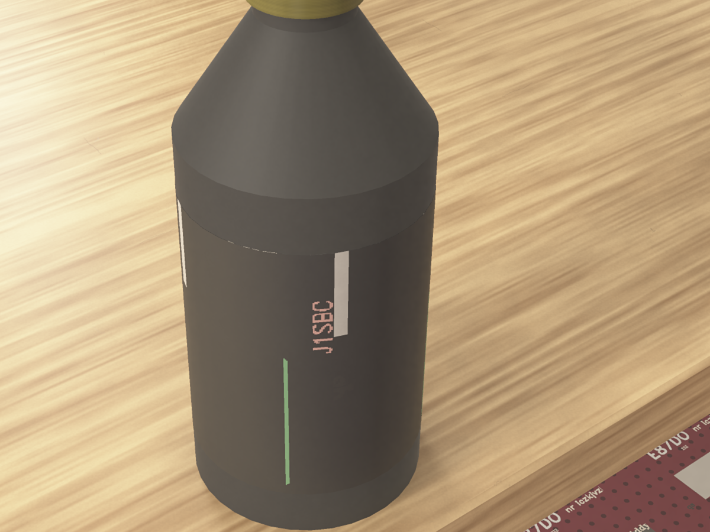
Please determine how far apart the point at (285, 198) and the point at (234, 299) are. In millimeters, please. Roughly 37 mm.
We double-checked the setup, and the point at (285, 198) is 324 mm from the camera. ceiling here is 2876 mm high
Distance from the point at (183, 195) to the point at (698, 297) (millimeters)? I get 219 mm.
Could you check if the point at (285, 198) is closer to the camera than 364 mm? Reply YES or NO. YES
